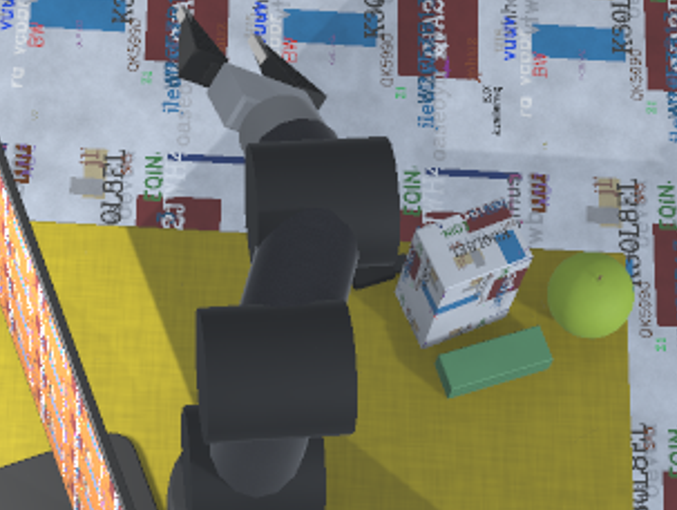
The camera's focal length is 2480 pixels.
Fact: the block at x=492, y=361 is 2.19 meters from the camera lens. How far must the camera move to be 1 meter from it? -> Going by the figure you gave, it's 1.19 meters.
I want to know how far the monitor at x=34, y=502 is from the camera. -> That's 2.12 meters.
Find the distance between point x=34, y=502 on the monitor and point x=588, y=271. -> 0.52 meters
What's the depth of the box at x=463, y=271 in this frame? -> It's 2.09 meters away.
